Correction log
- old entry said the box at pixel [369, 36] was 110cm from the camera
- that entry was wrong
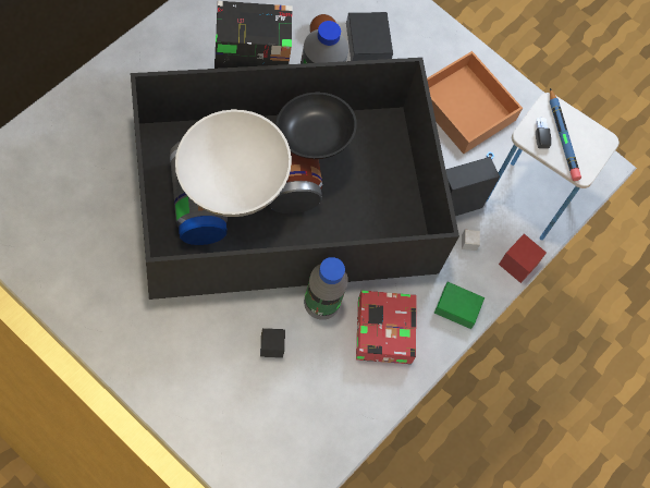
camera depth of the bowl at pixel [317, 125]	144cm
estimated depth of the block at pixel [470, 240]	147cm
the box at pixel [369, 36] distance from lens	158cm
